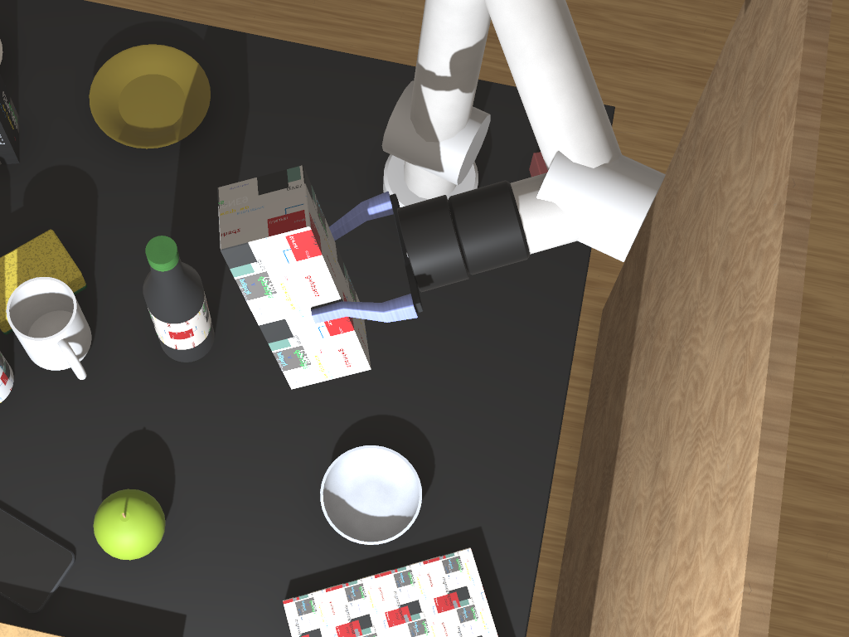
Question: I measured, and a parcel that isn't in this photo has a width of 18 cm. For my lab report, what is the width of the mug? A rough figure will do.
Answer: About 7 cm

